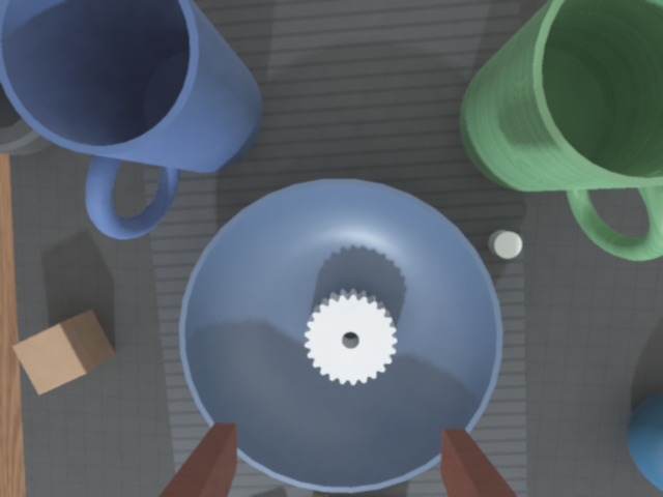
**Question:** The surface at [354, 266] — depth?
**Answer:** 26.6 centimeters.

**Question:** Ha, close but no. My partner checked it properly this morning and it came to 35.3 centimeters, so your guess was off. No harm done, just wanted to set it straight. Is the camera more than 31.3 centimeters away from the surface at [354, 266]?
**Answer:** Yep.

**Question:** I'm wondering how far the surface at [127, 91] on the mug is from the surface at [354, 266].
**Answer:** 21.1 centimeters.

